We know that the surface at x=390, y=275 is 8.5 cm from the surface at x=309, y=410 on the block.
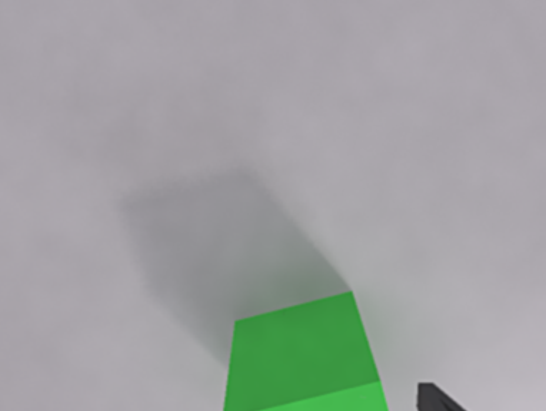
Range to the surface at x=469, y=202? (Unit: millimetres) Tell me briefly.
256 millimeters.

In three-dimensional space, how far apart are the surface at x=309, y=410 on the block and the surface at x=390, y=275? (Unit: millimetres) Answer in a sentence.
The answer is 85 millimeters.

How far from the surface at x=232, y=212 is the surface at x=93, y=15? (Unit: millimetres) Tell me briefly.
Straight line: 105 millimeters.

